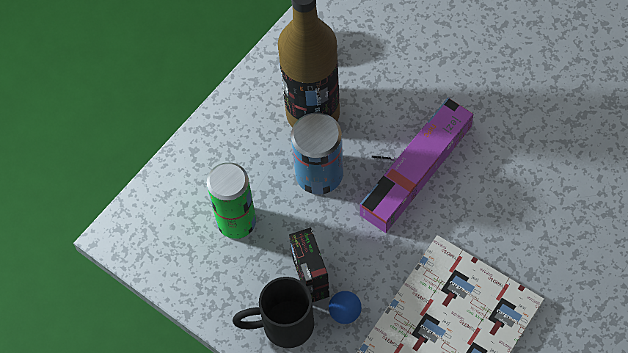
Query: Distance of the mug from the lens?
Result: The range from the camera to the mug is 178 centimeters.
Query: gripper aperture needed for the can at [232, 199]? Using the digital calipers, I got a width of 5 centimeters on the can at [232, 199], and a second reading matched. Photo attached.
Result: The physical width of the can at [232, 199] comes out to 5 centimeters.
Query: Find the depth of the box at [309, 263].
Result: The depth of the box at [309, 263] is 169 centimeters.
